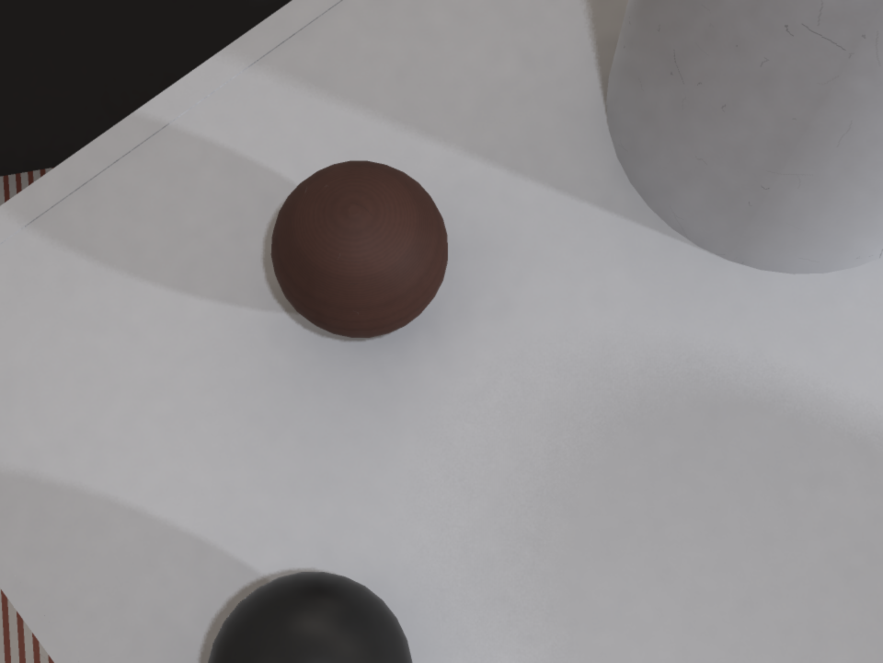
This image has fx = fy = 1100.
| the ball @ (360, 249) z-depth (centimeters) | 22.8 |
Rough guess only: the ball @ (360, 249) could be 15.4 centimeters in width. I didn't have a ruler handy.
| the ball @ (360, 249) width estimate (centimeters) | 3.8 |
